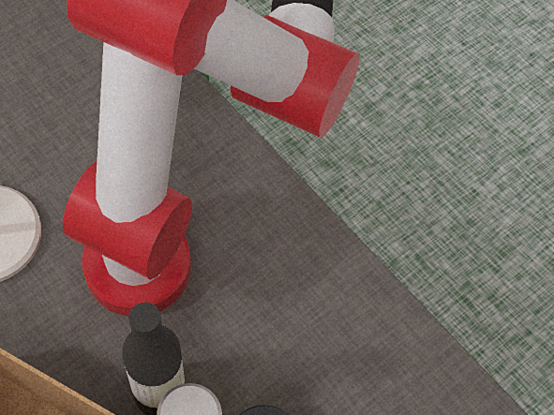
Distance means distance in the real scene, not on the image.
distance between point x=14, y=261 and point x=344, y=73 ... 46.3 centimetres.
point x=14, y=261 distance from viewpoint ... 113.2 centimetres.
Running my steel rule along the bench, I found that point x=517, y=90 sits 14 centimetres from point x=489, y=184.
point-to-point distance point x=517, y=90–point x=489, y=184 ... 14 centimetres.
